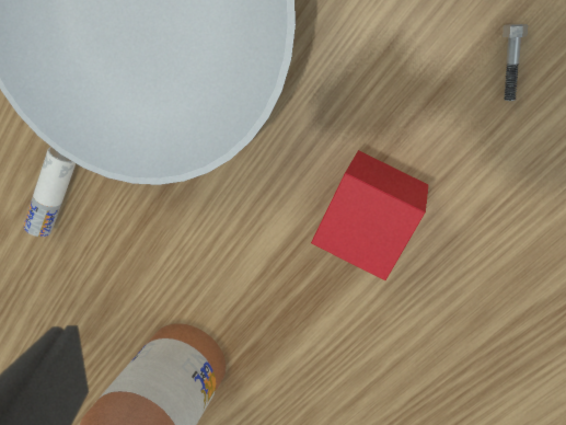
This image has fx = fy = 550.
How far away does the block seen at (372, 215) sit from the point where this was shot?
0.219 m

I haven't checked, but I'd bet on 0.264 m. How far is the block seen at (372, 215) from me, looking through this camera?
0.219 m

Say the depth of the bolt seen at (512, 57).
0.21 m

